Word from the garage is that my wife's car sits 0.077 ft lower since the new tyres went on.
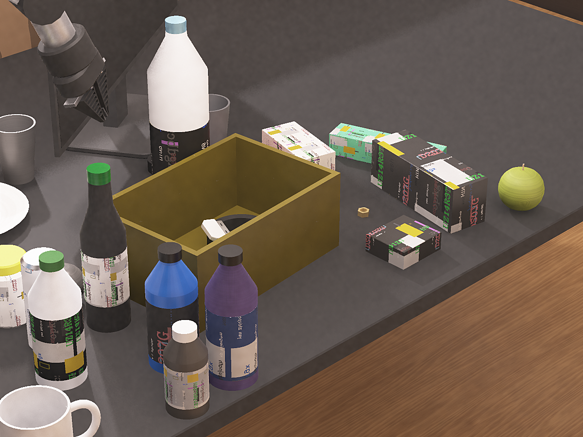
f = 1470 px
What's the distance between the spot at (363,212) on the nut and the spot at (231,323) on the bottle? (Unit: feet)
1.6
